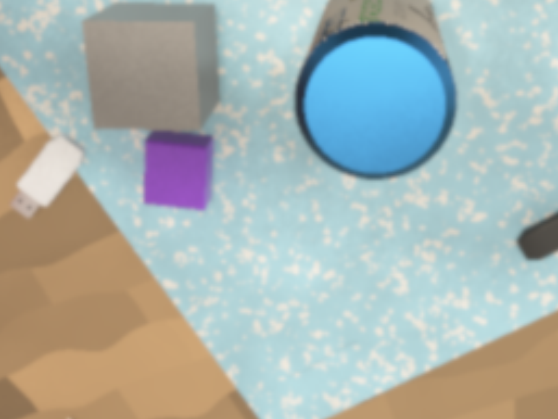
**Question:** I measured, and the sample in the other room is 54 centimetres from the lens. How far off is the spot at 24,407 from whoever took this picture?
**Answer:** 50.6 centimetres.

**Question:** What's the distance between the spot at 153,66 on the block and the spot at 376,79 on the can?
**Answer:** 13 centimetres.

